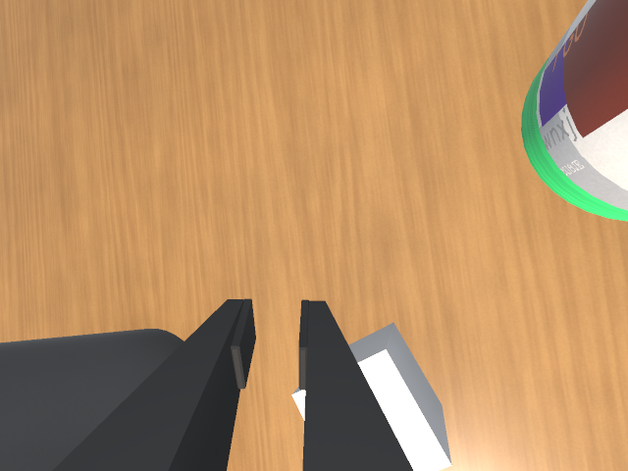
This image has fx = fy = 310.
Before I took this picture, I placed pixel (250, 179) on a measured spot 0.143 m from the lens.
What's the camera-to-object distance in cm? 14.3 cm.
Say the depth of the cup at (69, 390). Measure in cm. 9 cm.
